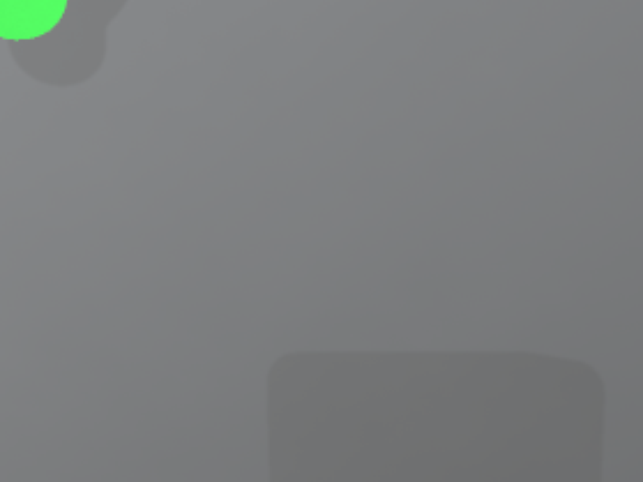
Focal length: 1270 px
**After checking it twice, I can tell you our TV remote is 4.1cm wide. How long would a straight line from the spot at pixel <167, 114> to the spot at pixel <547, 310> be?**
19.2cm

